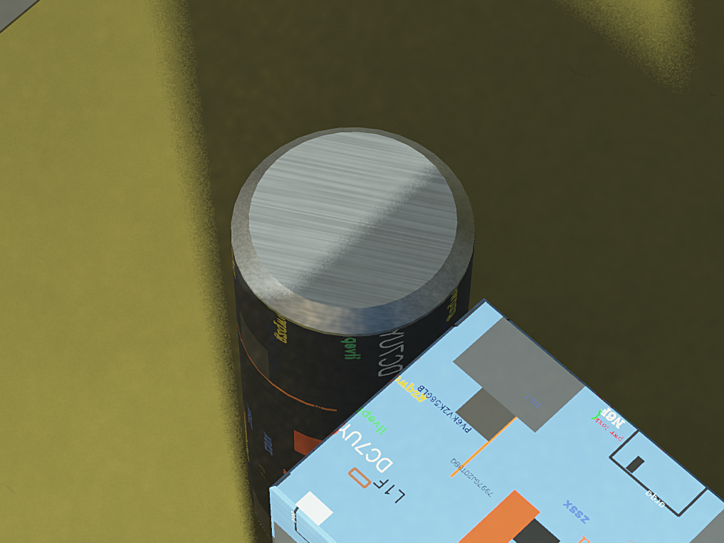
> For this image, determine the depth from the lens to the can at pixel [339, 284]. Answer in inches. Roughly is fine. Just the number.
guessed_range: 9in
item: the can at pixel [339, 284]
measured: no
20
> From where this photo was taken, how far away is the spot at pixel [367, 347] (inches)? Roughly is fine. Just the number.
20
